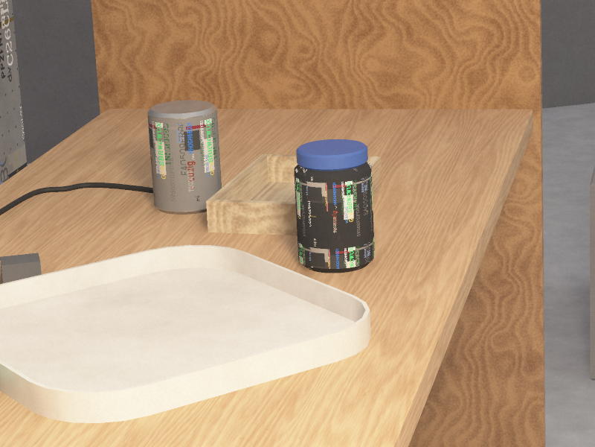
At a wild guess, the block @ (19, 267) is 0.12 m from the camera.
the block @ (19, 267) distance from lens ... 1.7 m
